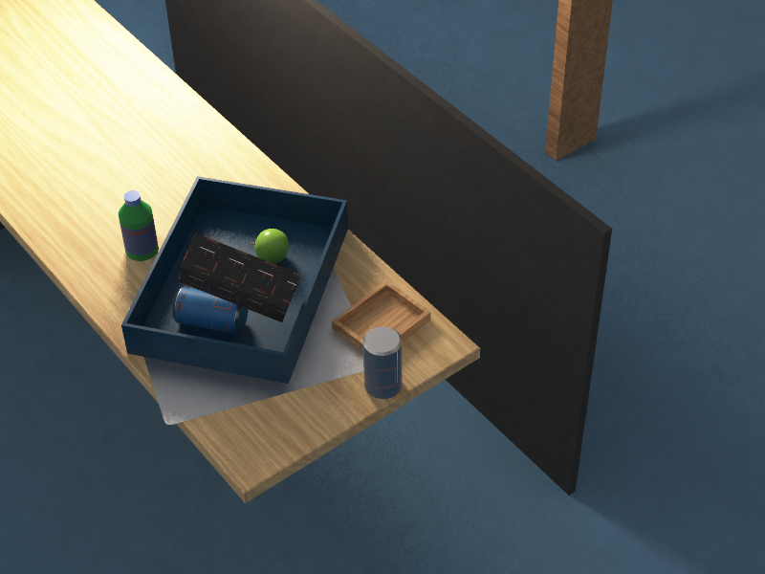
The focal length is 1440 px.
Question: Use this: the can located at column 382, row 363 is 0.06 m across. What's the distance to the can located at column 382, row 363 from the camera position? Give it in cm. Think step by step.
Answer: Real span = 6.0 cm (your figure)
Opposite edges: (363, 362), (402, 362)
Span in the image = 402 - 363 = 39 px
Distance = focal length × real span / span in the image = 1440 × 6.0 / 39 = 221.5 cm
